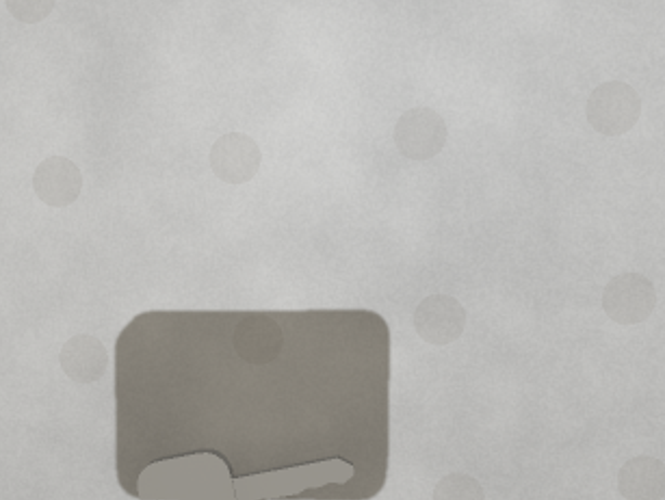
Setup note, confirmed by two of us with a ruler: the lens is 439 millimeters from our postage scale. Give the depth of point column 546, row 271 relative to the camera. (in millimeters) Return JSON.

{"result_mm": 166}

